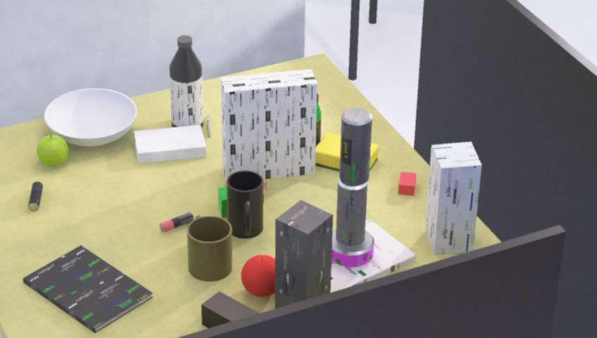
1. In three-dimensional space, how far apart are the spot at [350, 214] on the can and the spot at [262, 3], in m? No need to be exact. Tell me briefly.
About 0.9 metres.
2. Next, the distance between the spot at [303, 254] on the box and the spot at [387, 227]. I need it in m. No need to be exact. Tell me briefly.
My estimate is 0.4 metres.
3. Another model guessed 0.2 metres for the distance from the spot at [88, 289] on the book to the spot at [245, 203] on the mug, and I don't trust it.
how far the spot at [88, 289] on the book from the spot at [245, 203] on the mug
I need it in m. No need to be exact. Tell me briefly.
It's about 0.3 metres.
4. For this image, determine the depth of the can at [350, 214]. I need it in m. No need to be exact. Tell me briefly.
2.7 metres.
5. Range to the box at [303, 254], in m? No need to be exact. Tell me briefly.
Looks like 2.6 metres.
